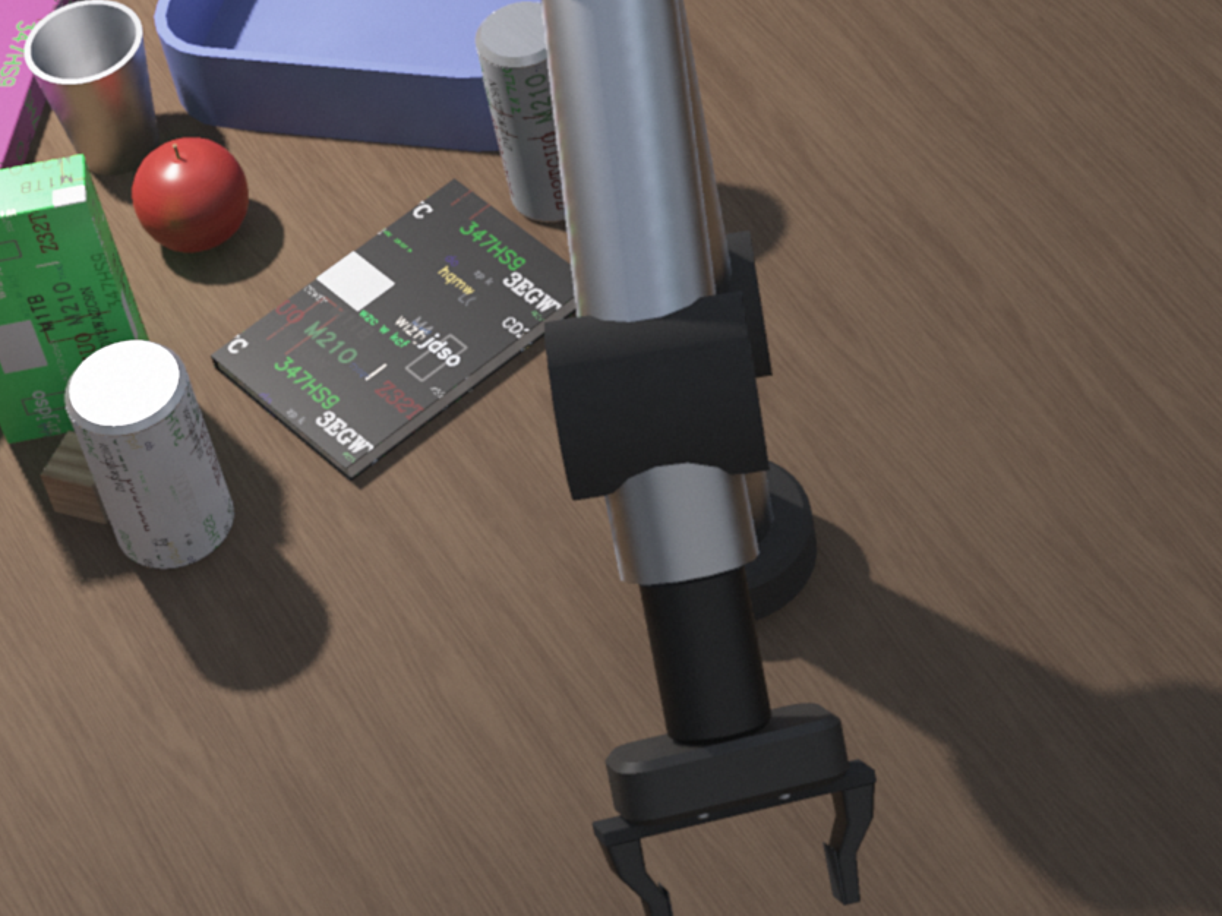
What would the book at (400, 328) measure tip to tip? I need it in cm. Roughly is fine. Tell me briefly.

19 cm end to end.

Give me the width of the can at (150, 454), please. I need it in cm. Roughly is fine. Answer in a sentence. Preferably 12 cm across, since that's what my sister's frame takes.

It's about 6 cm across.

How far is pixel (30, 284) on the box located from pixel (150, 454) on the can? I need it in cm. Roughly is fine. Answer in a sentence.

It comes to 13 cm.

